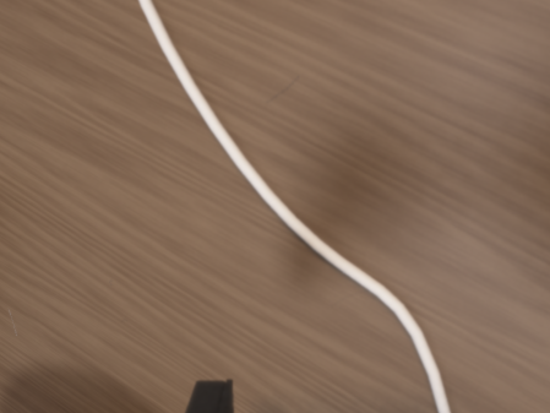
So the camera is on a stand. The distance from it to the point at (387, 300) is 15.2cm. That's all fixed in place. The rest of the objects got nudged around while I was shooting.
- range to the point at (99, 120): 18.4cm
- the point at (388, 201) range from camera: 14.5cm
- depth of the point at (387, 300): 15.2cm
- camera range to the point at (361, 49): 13.4cm
